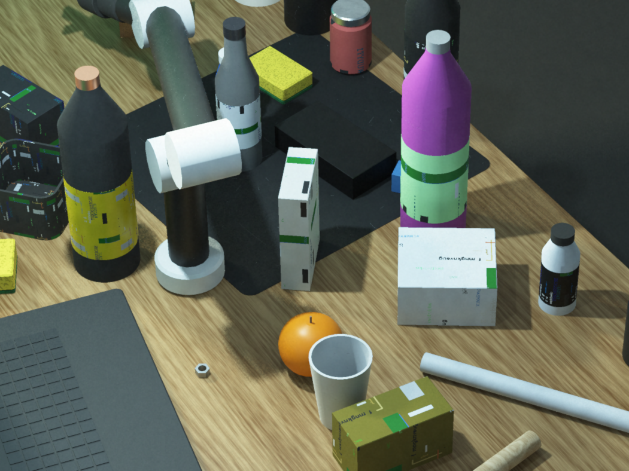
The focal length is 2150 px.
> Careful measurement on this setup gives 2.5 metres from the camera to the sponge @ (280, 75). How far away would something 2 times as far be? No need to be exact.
That would be 5 metres.
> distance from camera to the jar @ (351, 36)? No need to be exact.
The camera is 2.5 metres from the jar @ (351, 36).
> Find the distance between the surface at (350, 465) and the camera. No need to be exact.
The depth is 2 metres.
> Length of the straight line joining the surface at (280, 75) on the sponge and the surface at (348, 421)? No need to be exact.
I get 0.6 metres.
